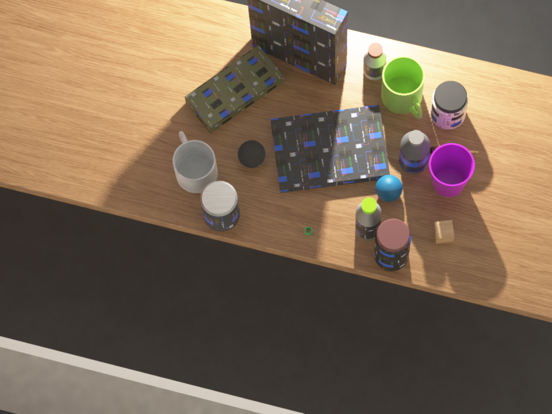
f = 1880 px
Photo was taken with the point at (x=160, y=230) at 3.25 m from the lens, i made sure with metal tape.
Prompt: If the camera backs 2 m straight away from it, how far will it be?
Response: Going by the figure you gave, it's 5.25 m.

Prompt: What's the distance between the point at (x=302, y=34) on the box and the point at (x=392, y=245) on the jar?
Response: It comes to 0.33 m.

